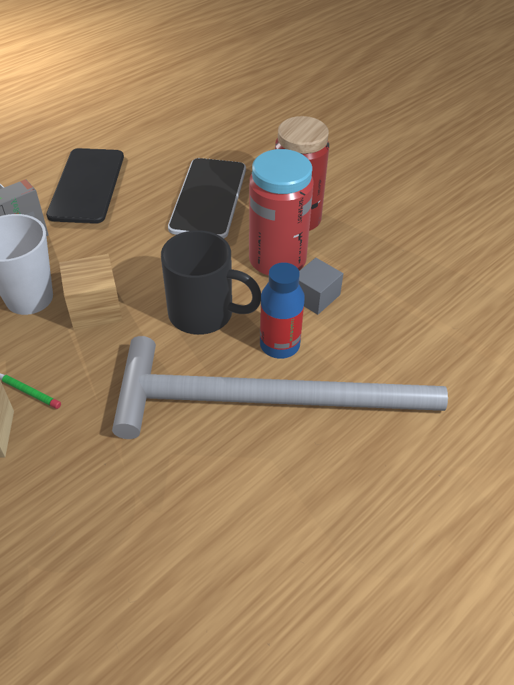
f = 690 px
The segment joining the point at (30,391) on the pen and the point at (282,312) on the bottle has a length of 266 millimeters.
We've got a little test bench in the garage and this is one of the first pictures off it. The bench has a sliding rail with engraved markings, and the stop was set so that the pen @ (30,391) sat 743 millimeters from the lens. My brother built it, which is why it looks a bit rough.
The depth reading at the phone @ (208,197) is 967 millimeters.
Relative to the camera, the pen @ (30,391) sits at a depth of 743 millimeters.
